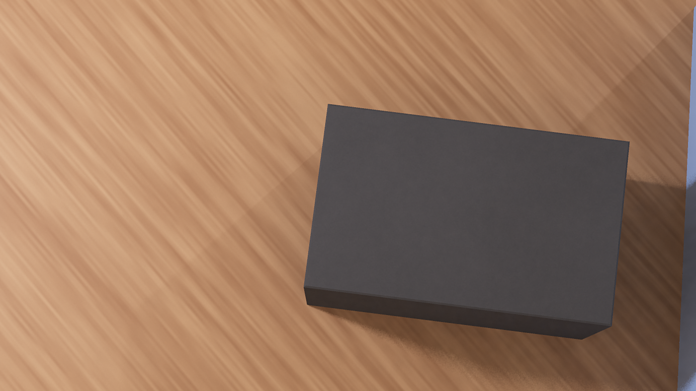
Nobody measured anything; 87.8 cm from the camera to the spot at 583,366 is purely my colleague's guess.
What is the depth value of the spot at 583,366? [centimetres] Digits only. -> 74.4
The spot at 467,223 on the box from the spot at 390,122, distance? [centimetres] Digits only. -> 5.7
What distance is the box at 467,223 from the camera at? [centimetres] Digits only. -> 67.1
